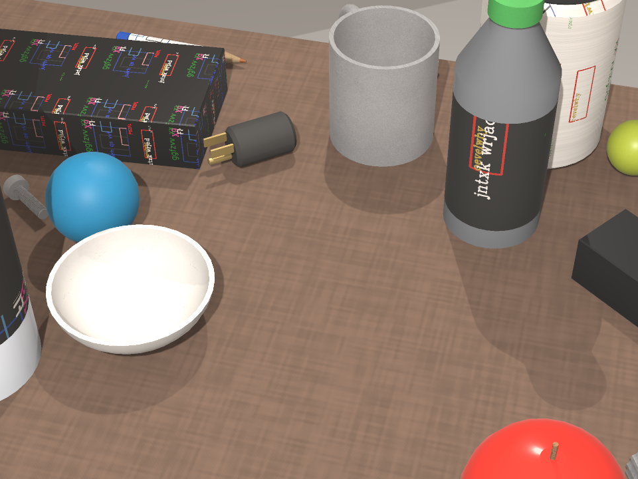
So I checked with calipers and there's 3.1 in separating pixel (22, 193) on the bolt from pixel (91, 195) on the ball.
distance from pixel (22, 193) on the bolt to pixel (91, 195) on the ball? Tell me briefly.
Based on your figure, 3.1 in.
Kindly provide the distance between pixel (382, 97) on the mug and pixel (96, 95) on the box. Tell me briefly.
7.4 in
